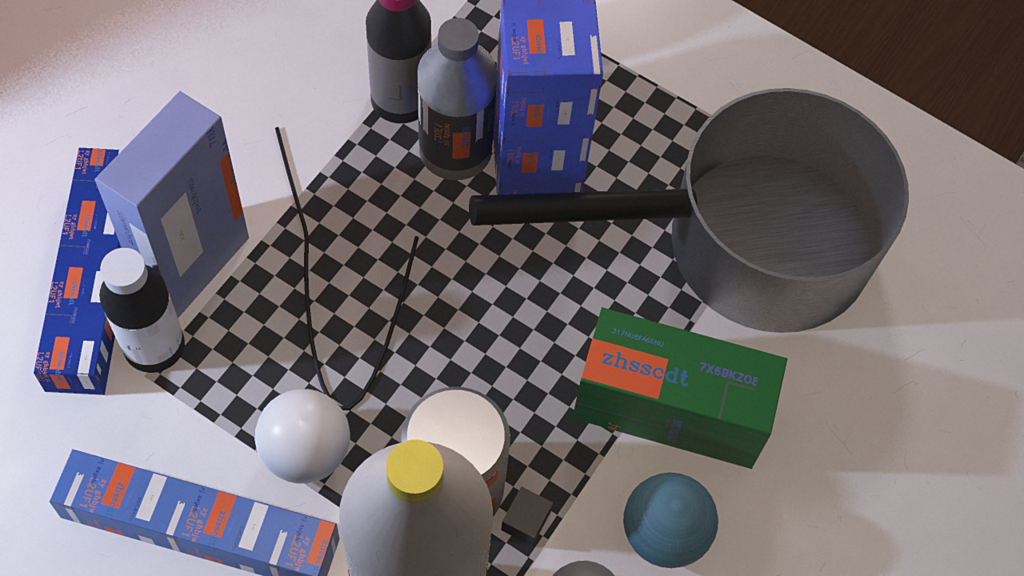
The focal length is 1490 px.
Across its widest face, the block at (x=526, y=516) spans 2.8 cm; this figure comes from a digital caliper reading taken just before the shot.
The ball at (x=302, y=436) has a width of 6.7 cm.
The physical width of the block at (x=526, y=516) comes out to 2.8 cm.
